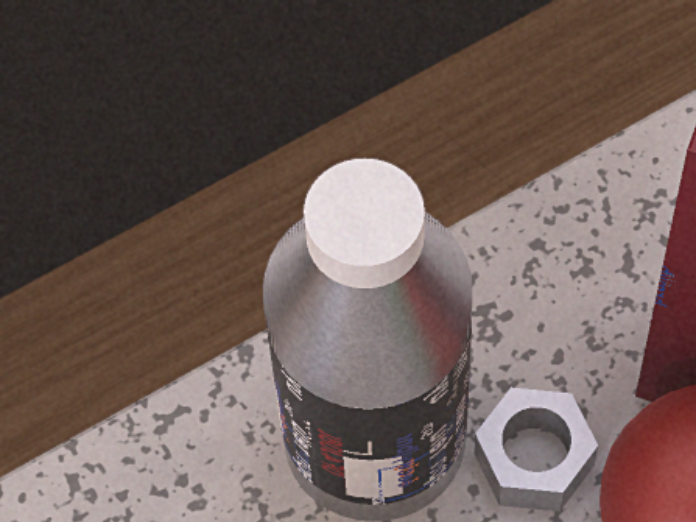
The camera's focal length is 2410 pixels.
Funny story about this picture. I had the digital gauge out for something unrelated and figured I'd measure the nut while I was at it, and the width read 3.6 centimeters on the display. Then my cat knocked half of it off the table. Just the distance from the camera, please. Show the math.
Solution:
True span ≈ 3.6 cm (as stated)
Endpoints: (476, 443), (595, 455)
Span in the image = √((595 - 476)² + (455 - 443)²) = 120 px
Distance = focal length × true span / span in the image = 2410 × 3.6 / 120 = 72.3 cm
